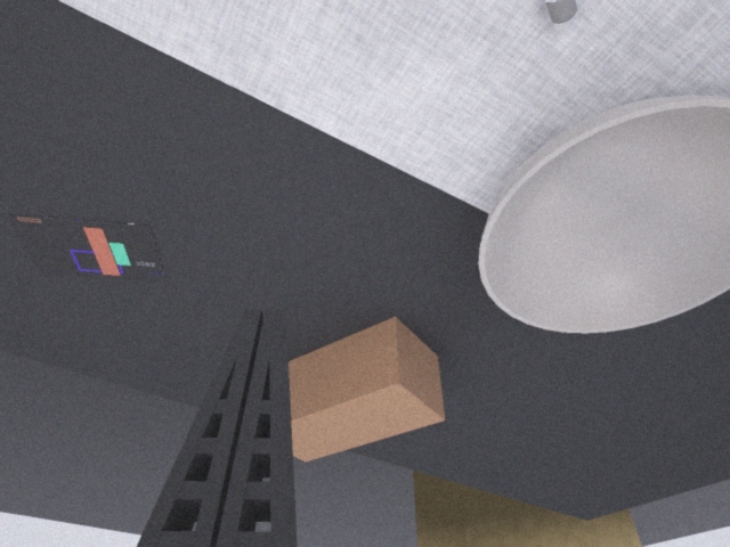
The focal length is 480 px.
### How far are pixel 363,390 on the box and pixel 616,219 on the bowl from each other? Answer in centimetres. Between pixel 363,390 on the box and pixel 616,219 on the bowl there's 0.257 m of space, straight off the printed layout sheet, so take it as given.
25.7 centimeters.

